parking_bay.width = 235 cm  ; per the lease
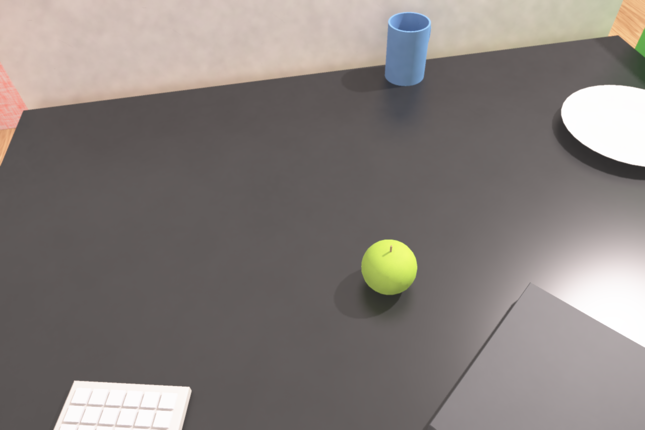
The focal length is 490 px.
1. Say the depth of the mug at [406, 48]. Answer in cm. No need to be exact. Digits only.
86
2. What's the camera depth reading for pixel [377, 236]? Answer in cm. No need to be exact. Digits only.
67
